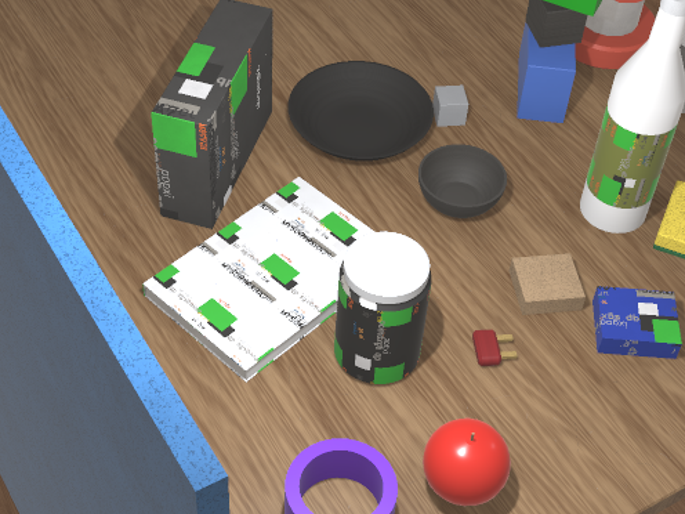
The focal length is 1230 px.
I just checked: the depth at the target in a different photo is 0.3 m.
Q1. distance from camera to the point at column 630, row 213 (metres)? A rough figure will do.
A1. 1.4

